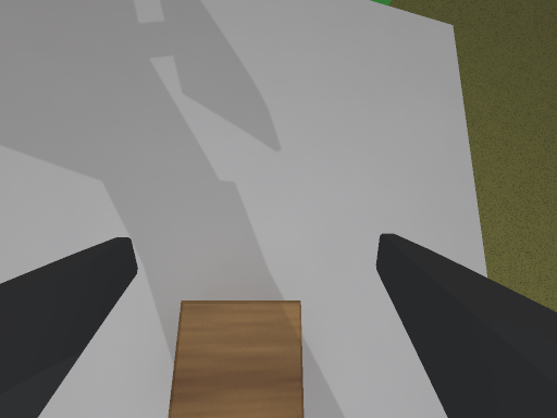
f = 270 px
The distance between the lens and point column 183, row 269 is 14 centimeters.
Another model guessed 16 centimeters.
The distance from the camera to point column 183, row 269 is 14 centimeters.
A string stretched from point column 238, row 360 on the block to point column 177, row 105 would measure 15.1 centimeters.
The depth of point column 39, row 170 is 14.3 centimeters.
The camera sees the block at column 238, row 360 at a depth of 9.2 centimeters.
